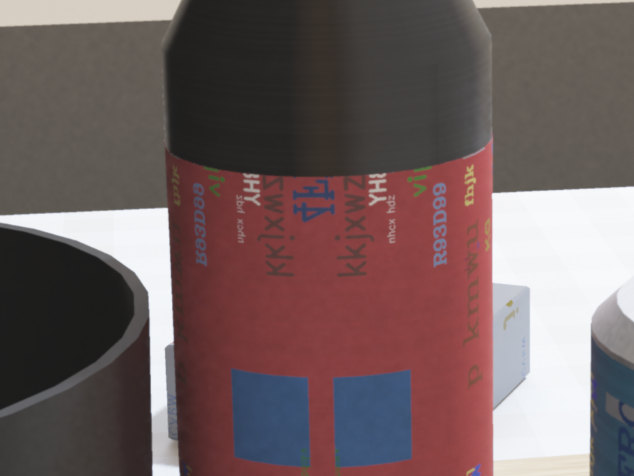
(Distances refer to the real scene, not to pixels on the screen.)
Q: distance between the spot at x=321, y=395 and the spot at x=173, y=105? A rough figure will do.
6 centimeters
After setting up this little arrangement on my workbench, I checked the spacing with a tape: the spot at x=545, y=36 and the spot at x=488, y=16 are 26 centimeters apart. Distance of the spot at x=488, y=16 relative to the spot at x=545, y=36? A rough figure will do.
26 centimeters
